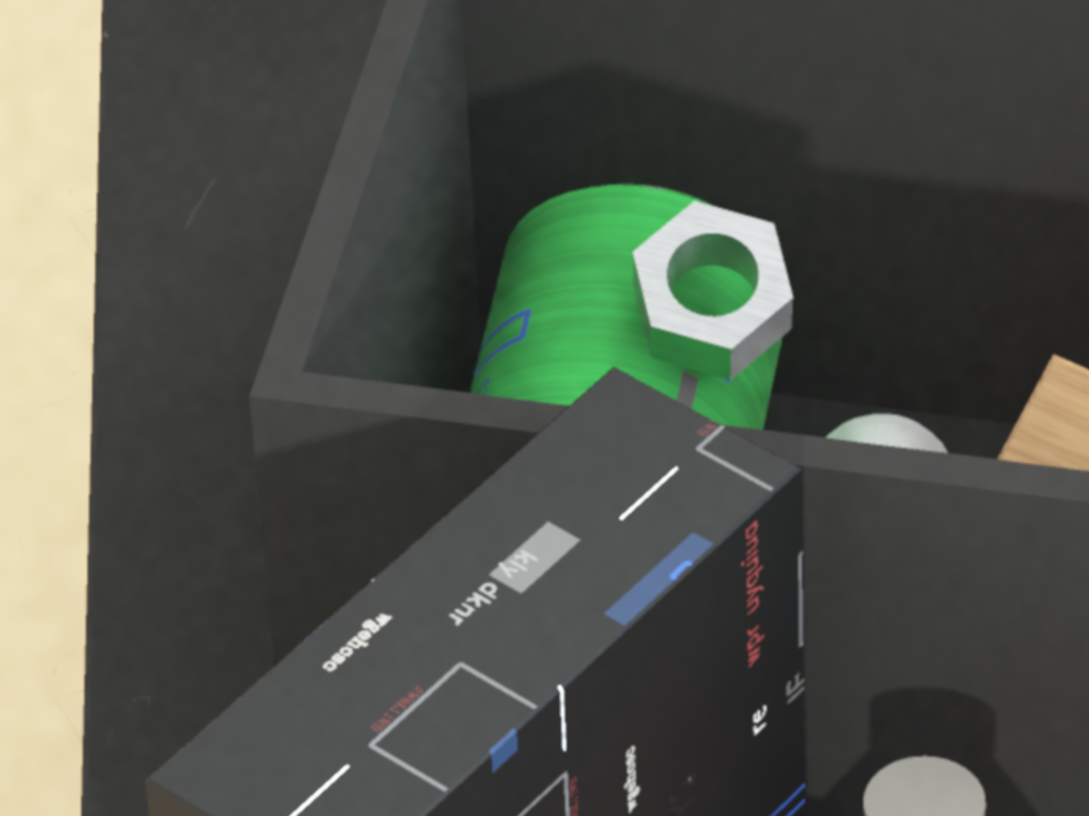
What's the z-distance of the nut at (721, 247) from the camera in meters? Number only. 1.79
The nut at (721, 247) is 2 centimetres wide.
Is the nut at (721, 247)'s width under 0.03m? yes
